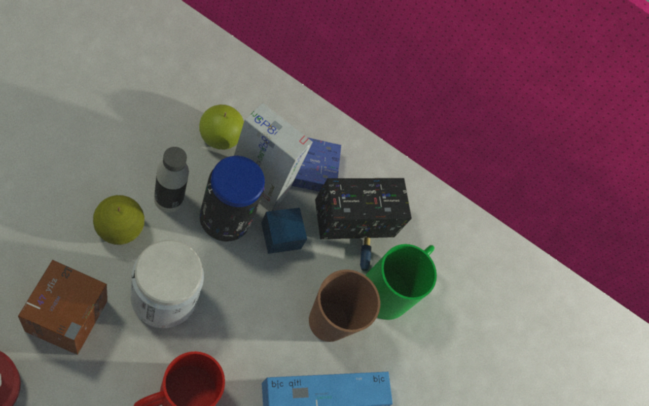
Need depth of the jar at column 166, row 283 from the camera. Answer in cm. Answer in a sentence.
In camera coordinates, the jar at column 166, row 283 has a depth of 89 cm.
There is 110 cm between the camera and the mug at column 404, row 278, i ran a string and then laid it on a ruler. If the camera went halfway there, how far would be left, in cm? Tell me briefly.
It works out to 55 cm.
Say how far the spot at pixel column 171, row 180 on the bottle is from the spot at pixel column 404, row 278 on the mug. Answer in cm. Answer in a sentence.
A string stretched from the spot at pixel column 171, row 180 on the bottle to the spot at pixel column 404, row 278 on the mug would measure 38 cm.
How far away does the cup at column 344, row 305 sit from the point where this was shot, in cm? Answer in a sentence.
The camera is separated from the cup at column 344, row 305 by 105 cm.
